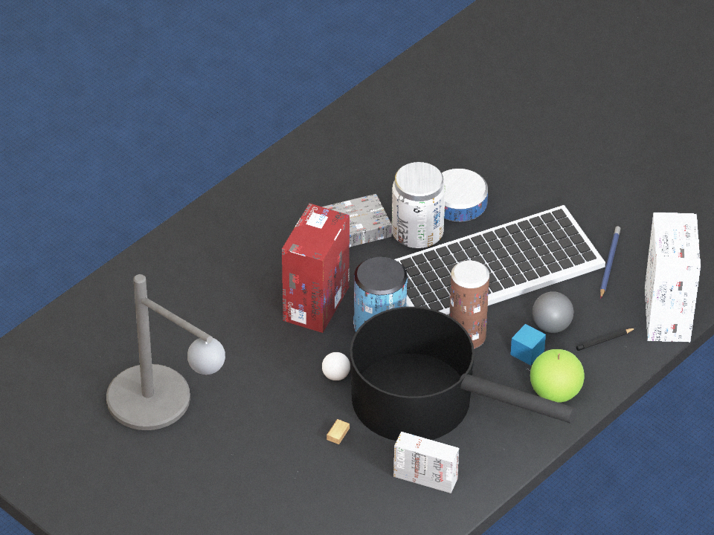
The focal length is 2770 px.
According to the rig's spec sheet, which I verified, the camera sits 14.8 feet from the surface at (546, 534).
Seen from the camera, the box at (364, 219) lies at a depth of 12.4 feet.
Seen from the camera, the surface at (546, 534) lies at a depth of 14.8 feet.
